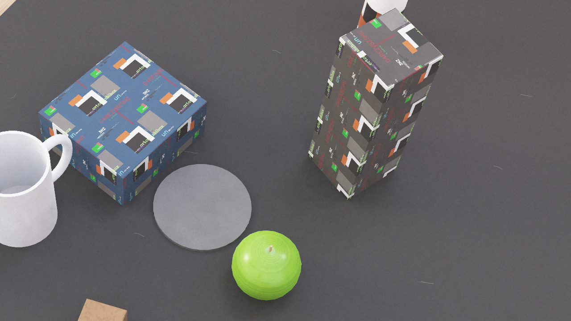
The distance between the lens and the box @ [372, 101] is 0.938 metres.
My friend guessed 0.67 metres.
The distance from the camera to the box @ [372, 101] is 0.938 metres.
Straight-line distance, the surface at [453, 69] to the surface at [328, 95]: 0.259 metres.
